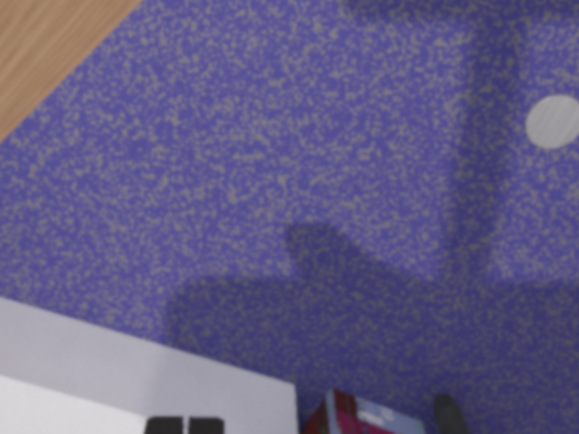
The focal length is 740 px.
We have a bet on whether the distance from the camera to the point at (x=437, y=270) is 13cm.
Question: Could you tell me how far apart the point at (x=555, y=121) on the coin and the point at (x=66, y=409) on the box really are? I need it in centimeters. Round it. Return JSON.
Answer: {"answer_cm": 18}

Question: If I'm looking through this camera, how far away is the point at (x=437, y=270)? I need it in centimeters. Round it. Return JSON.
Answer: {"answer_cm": 27}

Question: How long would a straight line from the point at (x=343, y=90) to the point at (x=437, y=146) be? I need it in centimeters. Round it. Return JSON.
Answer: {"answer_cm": 4}

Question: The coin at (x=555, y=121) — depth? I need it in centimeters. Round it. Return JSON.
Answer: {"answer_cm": 24}

